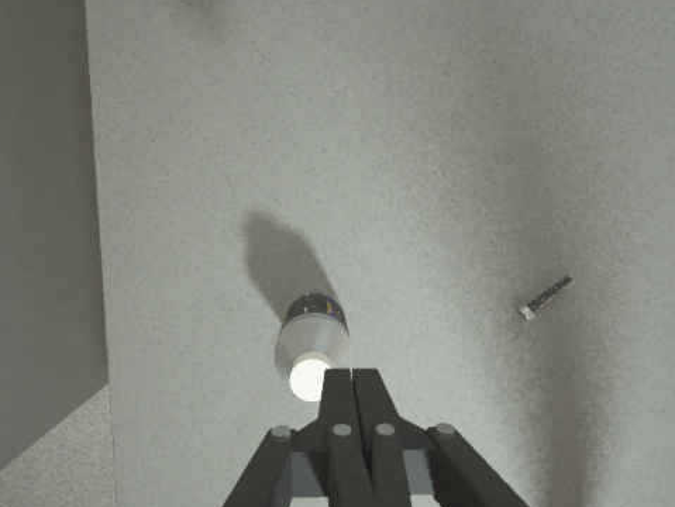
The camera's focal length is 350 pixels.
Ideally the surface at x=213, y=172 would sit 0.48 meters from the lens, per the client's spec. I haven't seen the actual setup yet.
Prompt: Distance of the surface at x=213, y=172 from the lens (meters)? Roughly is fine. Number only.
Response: 0.35

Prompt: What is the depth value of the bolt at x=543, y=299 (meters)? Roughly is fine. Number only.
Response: 0.37

